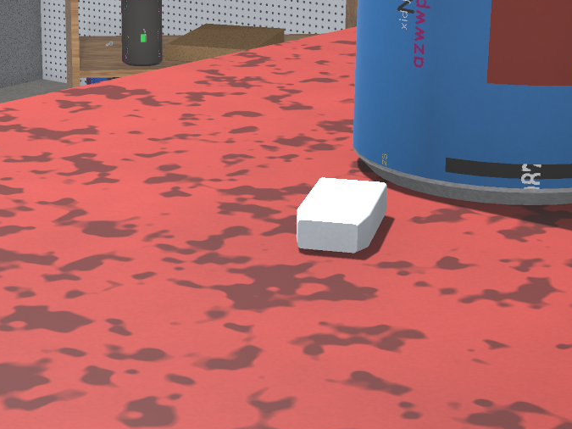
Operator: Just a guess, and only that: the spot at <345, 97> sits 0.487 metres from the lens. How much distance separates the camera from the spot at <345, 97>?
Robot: 0.415 metres
